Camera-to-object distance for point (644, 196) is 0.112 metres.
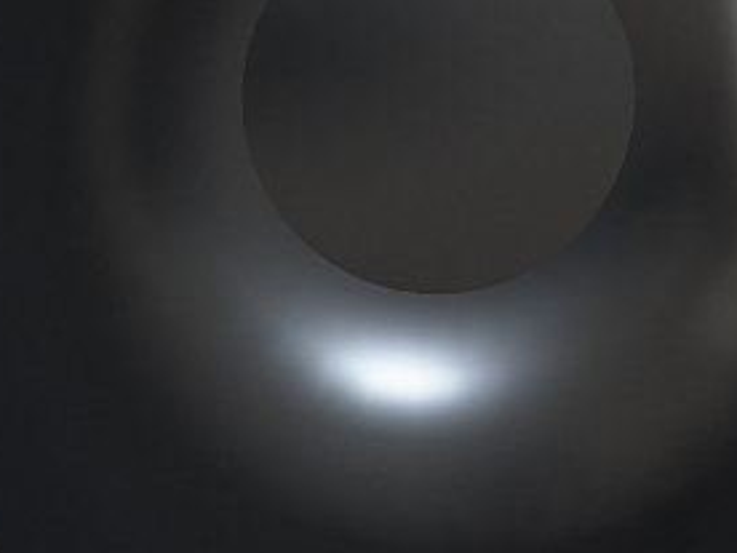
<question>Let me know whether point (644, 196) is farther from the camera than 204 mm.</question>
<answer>No.</answer>
